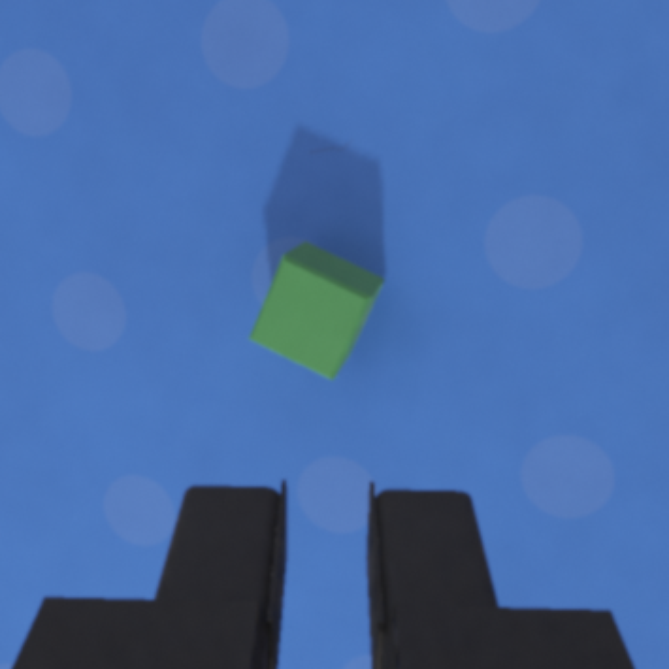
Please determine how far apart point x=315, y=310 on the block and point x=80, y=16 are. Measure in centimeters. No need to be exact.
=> 10 cm
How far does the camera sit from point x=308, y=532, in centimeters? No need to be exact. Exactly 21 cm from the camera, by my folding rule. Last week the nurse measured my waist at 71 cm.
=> 21 cm
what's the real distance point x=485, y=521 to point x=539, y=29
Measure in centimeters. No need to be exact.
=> 12 cm
